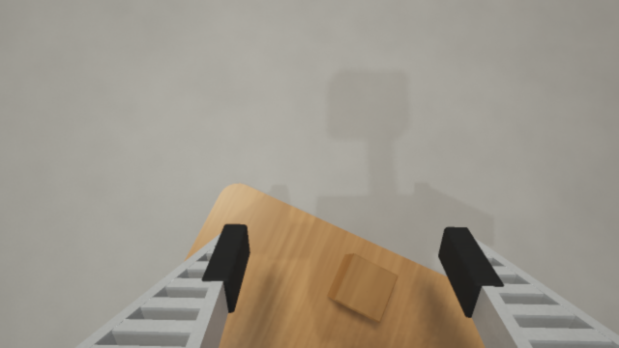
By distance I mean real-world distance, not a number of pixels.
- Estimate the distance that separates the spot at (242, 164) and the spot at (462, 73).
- 15.9 centimeters
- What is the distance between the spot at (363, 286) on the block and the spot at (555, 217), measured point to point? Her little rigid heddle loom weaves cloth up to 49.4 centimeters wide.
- 13.7 centimeters
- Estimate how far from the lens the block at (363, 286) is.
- 15.8 centimeters
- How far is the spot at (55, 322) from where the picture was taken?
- 16.4 centimeters
